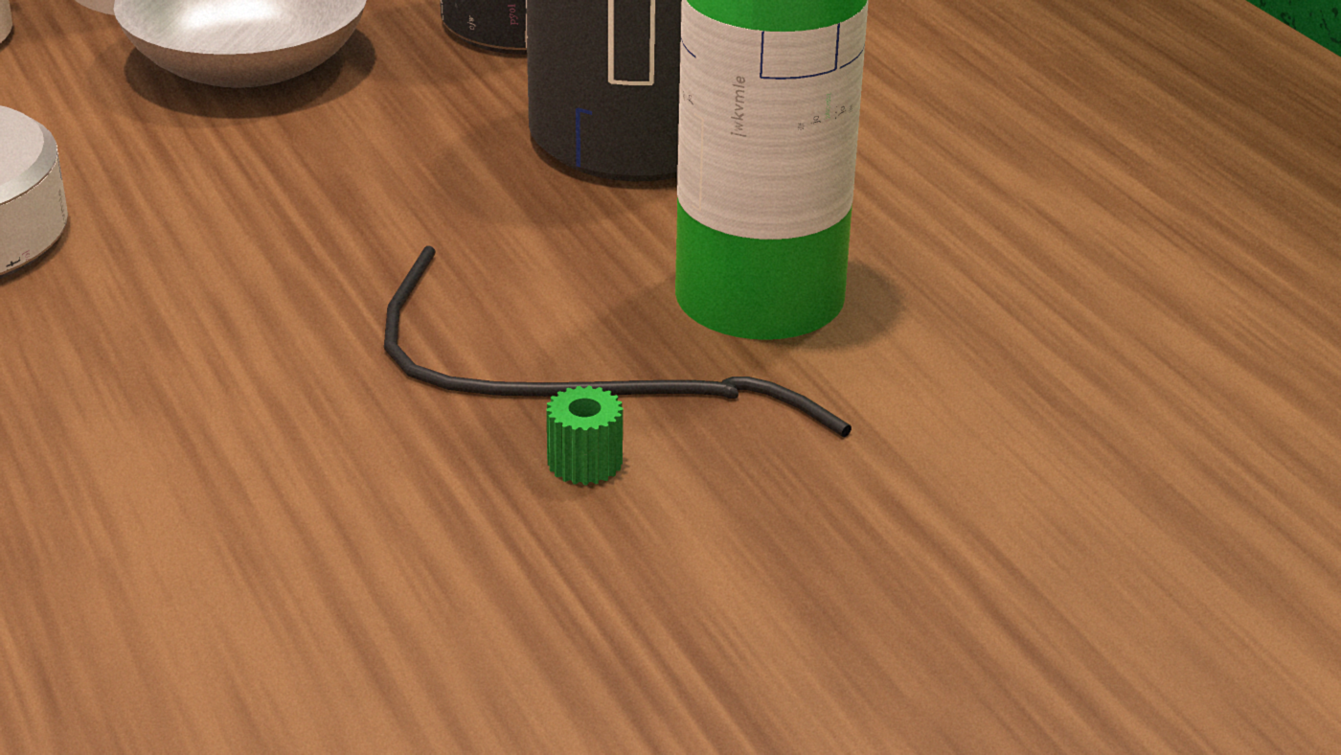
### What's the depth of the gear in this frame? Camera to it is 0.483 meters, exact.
0.483 meters

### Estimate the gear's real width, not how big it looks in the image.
About 0.017 meters

